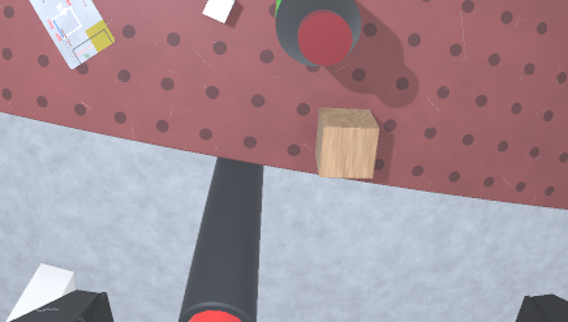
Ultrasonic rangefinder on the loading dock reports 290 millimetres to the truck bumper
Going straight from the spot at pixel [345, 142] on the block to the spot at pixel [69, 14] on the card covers 267 millimetres.
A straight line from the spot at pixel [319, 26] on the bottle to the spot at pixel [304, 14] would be 21 millimetres long.
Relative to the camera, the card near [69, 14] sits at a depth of 383 millimetres.
